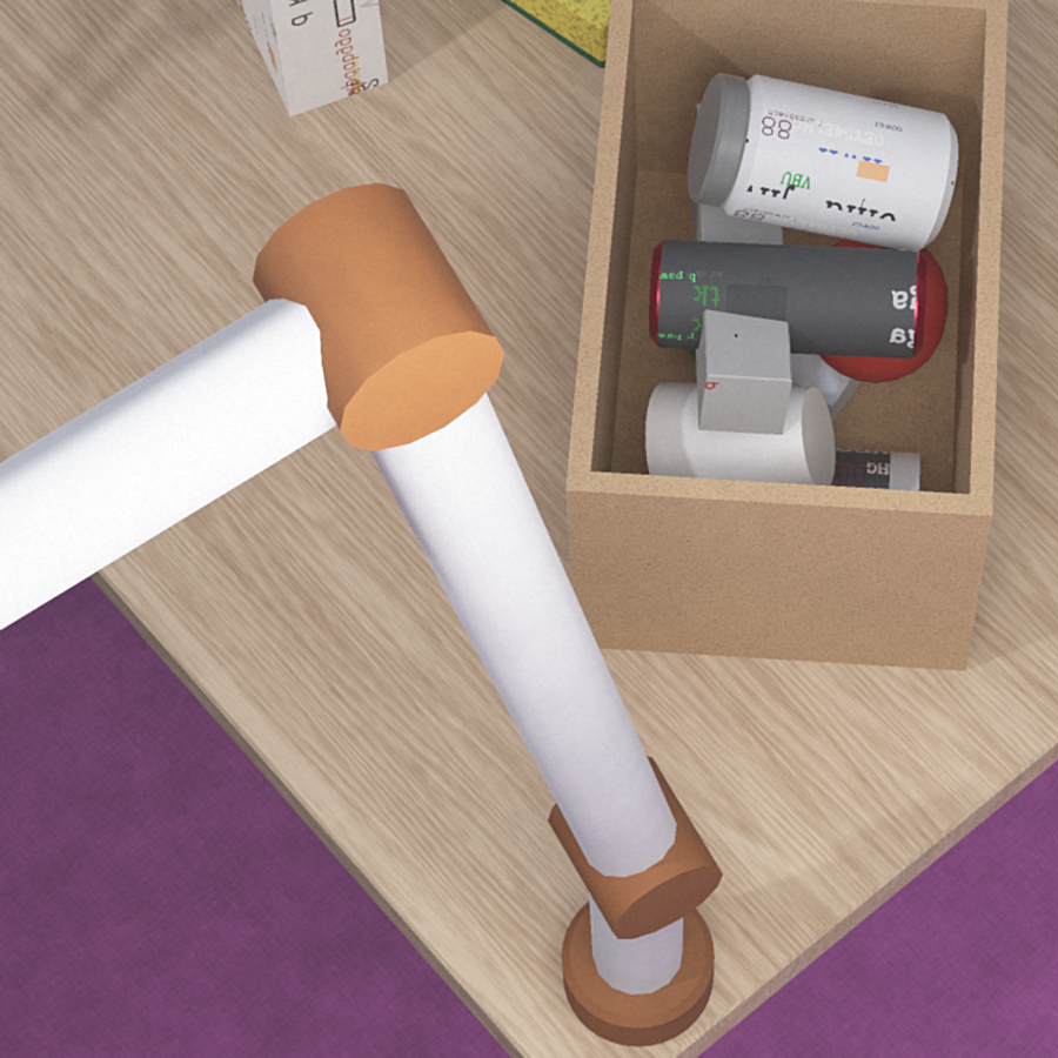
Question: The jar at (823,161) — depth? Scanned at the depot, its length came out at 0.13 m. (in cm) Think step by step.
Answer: Physical size ≈ 13.0 cm (as stated)
Edges: (692, 135), (952, 187)
Apparent size = √((952 - 692)² + (187 - 135)²) = 265 px
Focal length ≈ 3530 px
Depth = focal length × physical size / apparent size = 3530 × 13.0 / 265 = 173.2 cm
